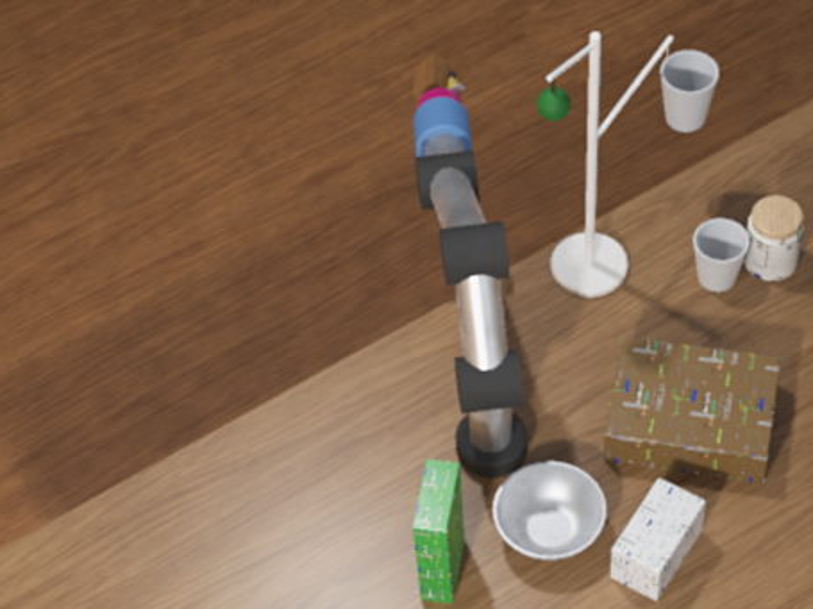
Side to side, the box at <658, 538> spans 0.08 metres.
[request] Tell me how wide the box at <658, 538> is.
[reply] 0.08 metres
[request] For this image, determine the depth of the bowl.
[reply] 2.48 metres
